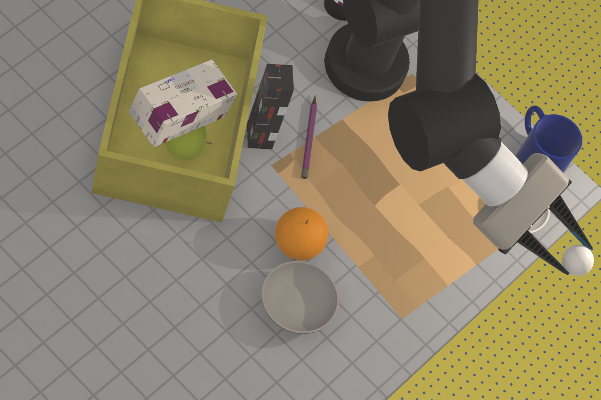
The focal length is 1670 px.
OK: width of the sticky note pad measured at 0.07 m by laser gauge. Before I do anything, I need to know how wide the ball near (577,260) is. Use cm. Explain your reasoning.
Depth ≈ 225.0 cm
Edges: (566, 249), (588, 271)
Apparent size = √((588 − 566)² + (271 − 249)²) = 31 px
Real size = depth × apparent size / focal length = 225.0 × 31 / 1670 = 4.2 cm
